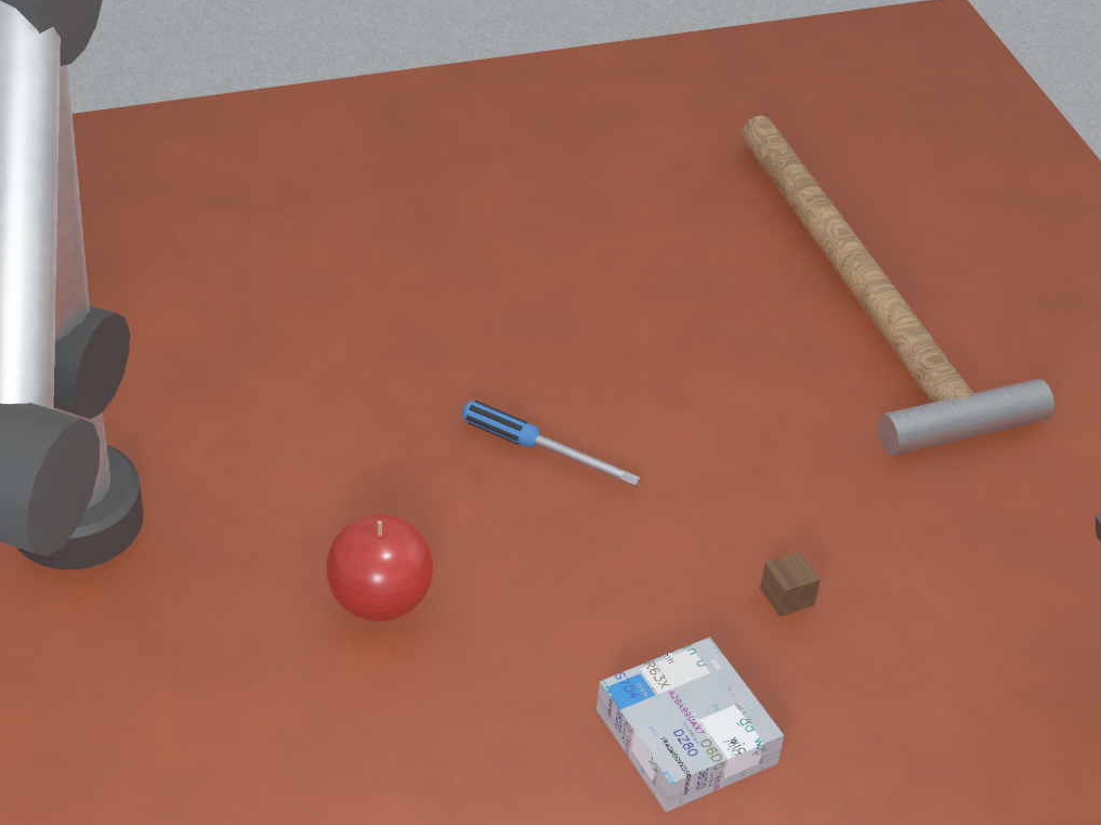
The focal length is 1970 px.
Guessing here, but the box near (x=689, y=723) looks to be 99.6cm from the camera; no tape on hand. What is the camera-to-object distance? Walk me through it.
Real span: about 7.5 cm
Edges: (631, 761), (745, 684)
Apparent span = sqrt((745 - 631)^2 + (761 - 684)^2) = 138 px
Distance = focal length * real span / apparent span = 1970 * 7.5 / 138 = 107.1 cm
